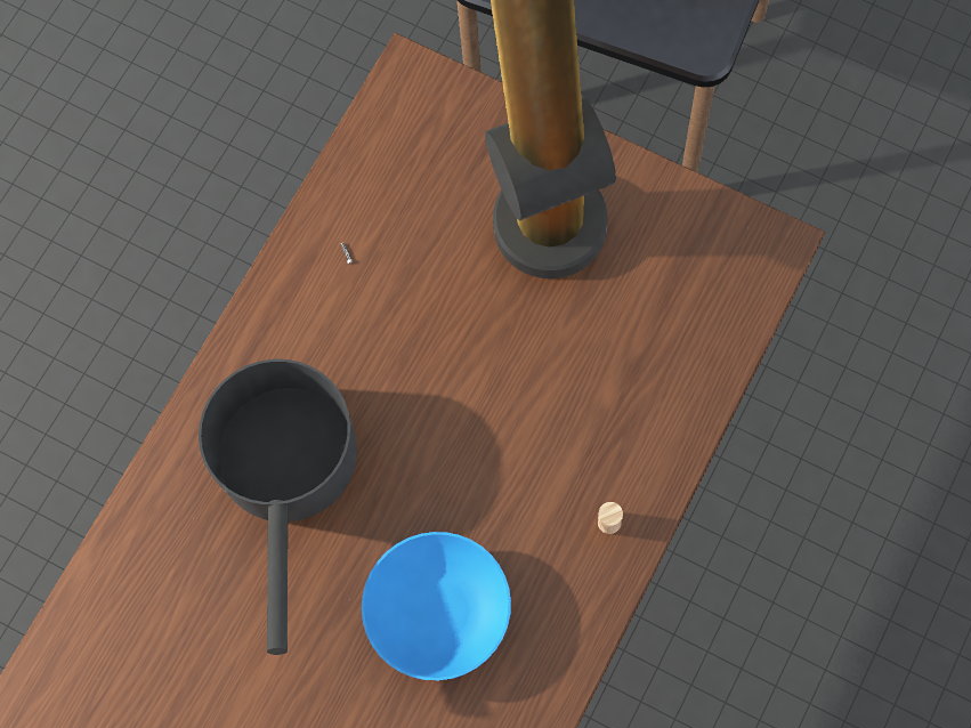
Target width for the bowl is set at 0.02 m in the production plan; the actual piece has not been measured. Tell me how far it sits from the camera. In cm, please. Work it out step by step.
Physical span ~ 16.6 cm
Edges: (362, 605), (510, 605)
Span in pixels = 510 - 362 = 148 px
Focal length ~ 1680 px
Distance from the camera = focal length * physical span / span in pixels = 1680 * 16.6 / 148 = 188.4 cm
